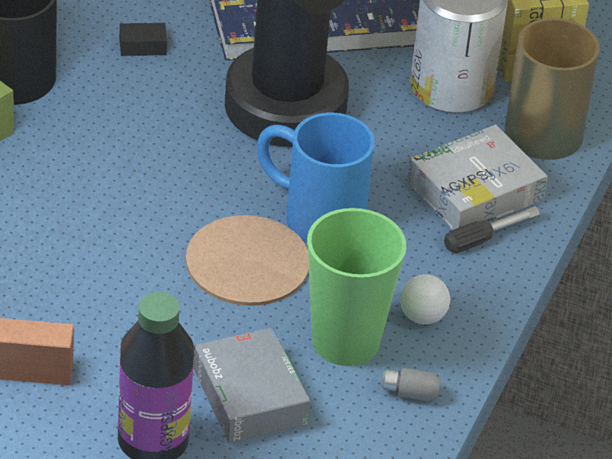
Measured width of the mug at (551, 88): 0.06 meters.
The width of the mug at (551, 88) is 0.06 meters.
